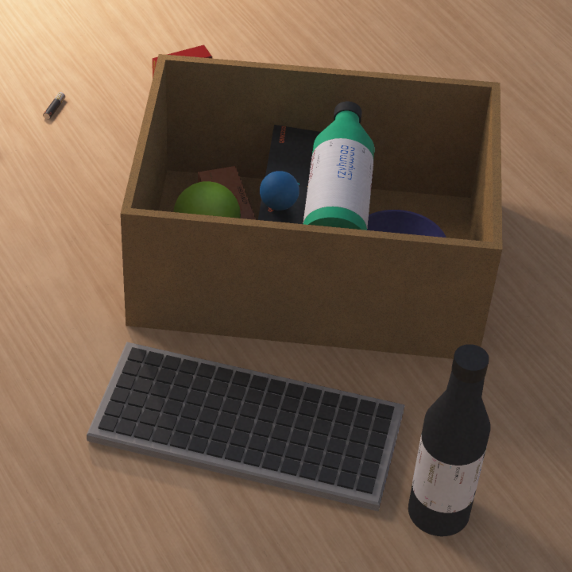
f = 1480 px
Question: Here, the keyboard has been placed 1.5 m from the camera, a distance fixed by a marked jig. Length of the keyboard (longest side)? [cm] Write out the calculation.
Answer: Distance = 150.0 cm (from the question)
Opposite edges: (106, 389), (390, 457)
Apparent span = √((390 − 106)² + (457 − 389)²) = 292 px
True span = distance × apparent span ÷ focal length = 150.0 × 292 ÷ 1480 = 29.6 cm
